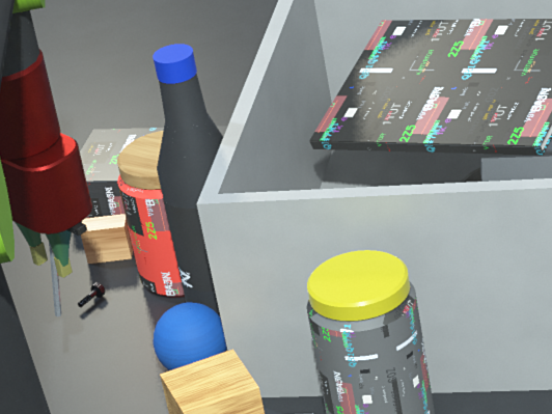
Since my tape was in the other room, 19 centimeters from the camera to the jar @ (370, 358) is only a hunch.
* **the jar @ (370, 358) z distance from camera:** 159.7 centimeters
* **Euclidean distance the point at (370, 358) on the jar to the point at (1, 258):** 48.8 centimeters
